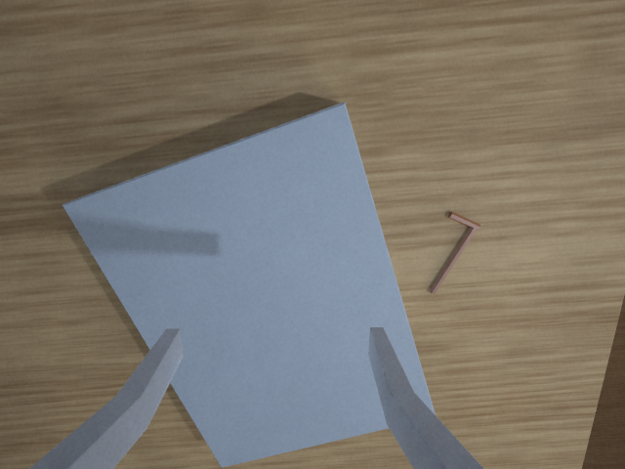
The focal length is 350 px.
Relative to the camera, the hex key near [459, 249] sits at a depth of 0.228 meters.
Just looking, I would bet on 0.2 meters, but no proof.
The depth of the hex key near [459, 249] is 0.228 meters.
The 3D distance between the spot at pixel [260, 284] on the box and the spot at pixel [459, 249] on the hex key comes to 0.13 meters.
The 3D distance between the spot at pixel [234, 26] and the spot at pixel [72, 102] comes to 0.105 meters.
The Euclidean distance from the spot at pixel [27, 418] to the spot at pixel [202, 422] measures 0.166 meters.
